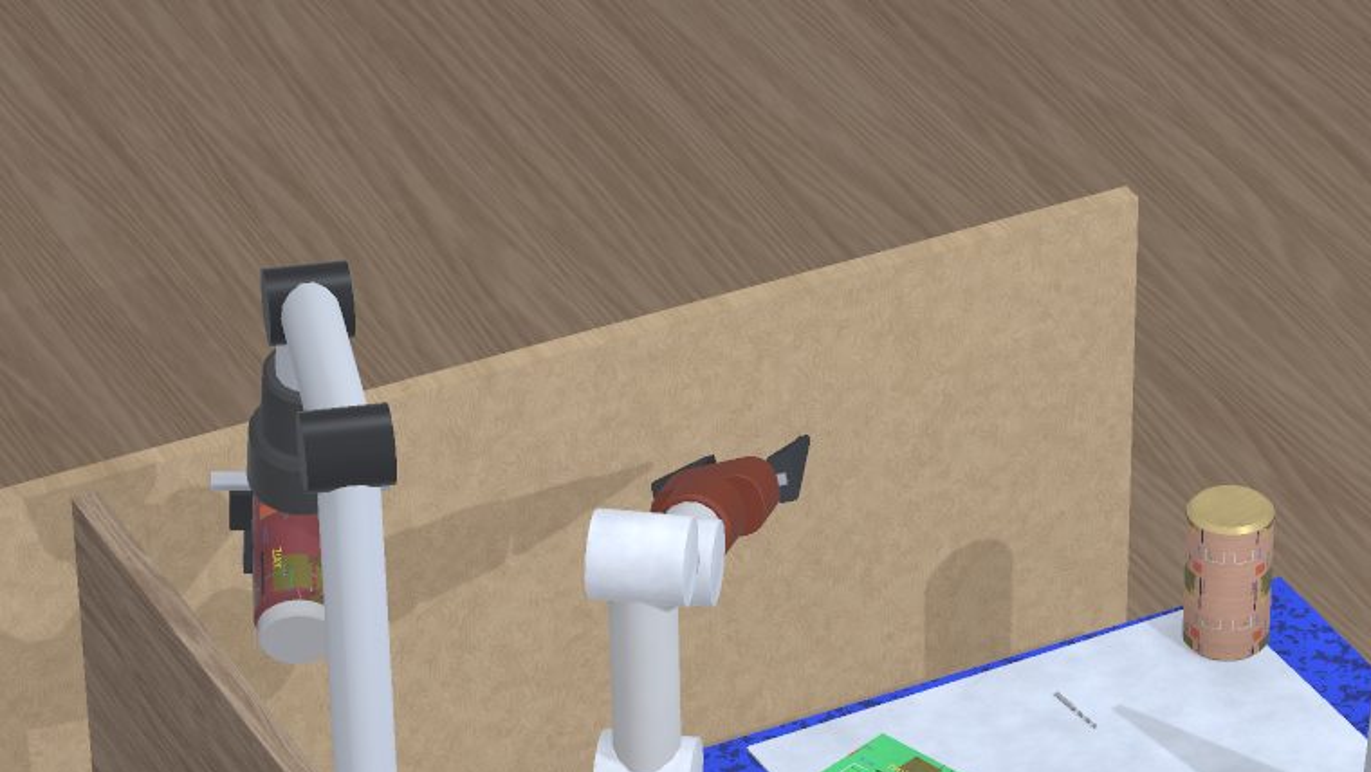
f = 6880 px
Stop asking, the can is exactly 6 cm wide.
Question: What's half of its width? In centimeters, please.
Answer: 3 cm

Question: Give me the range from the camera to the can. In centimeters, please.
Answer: Approximately 486 cm

